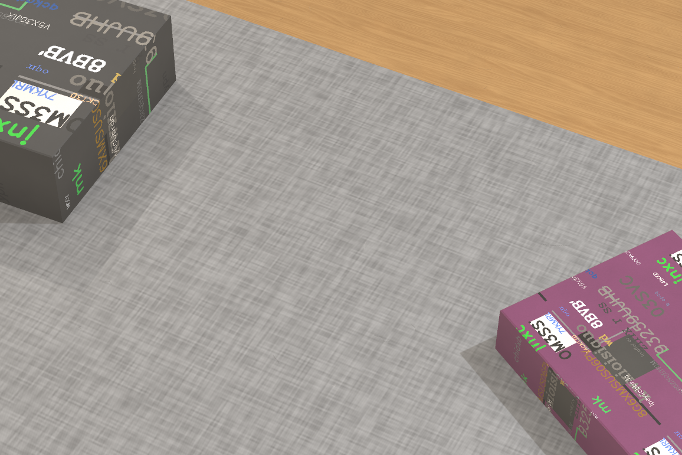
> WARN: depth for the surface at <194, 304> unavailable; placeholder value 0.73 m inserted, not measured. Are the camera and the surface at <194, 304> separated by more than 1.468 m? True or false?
False.
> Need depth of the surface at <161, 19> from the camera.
Roughly 1.052 m.
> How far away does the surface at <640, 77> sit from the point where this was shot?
Roughly 2.334 m.
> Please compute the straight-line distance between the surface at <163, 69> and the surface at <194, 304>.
Roughly 0.196 m.
